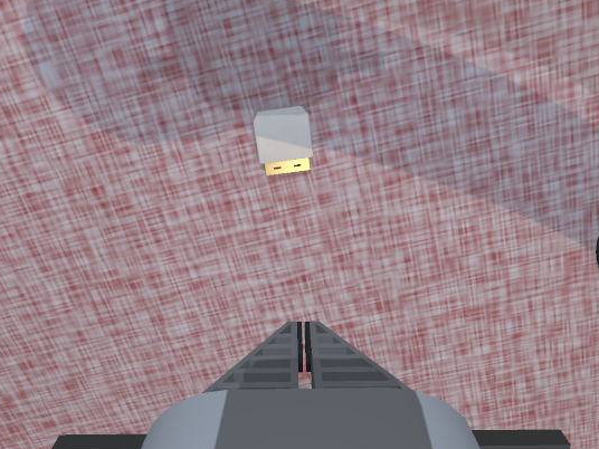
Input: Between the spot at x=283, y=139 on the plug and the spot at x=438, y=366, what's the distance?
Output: 243 mm.
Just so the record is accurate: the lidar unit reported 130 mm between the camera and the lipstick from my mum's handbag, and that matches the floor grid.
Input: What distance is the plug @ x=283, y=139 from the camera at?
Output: 339 mm.
